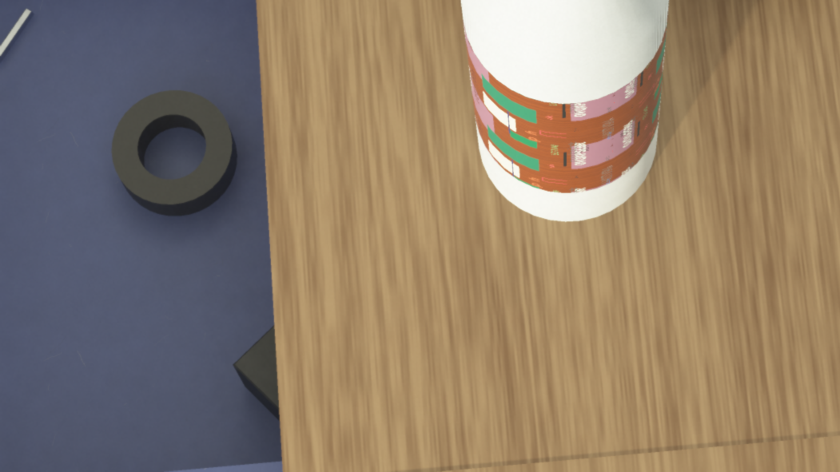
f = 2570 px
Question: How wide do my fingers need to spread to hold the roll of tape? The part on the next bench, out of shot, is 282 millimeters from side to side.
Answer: 56 millimeters

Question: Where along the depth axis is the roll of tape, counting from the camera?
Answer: 1202 millimeters

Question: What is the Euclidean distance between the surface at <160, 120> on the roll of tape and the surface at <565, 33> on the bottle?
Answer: 367 millimeters

